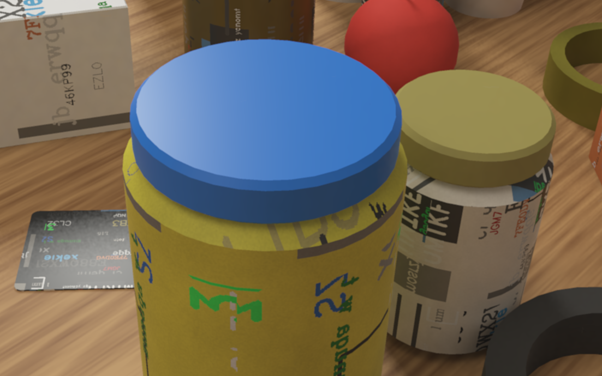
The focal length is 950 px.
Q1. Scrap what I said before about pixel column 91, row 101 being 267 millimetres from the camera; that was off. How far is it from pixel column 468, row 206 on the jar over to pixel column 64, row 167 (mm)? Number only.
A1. 232

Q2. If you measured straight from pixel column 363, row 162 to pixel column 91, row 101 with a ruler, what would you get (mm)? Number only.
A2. 268

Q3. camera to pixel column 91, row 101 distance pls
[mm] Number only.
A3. 492

